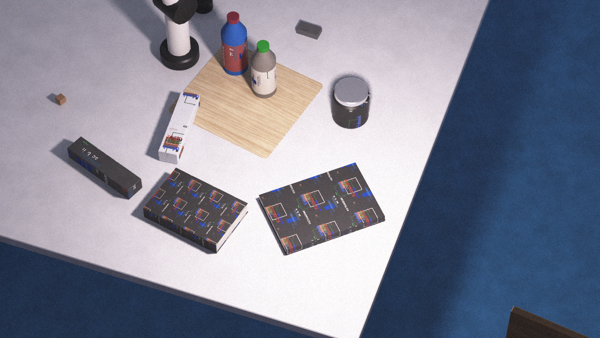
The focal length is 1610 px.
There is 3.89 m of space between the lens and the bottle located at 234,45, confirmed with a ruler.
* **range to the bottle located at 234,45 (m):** 3.89
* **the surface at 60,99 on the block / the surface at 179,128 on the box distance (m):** 0.31
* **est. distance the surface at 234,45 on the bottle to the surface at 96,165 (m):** 0.45
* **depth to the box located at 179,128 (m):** 3.83
